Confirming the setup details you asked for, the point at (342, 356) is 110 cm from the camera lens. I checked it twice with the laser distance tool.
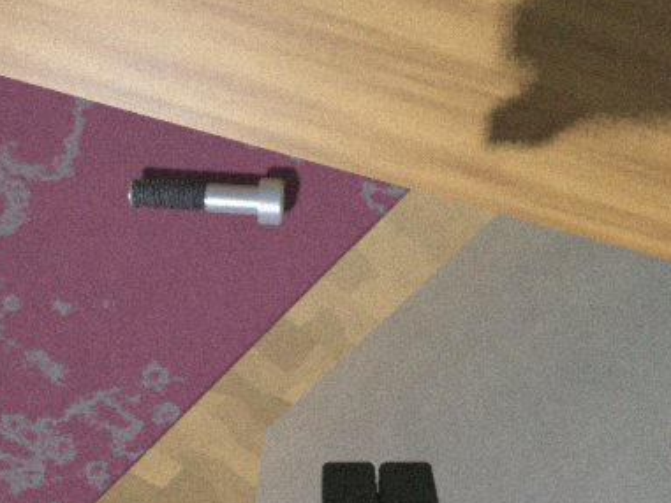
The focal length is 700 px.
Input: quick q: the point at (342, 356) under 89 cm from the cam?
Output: No.
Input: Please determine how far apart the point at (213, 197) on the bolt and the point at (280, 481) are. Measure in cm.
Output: 82.6 cm.
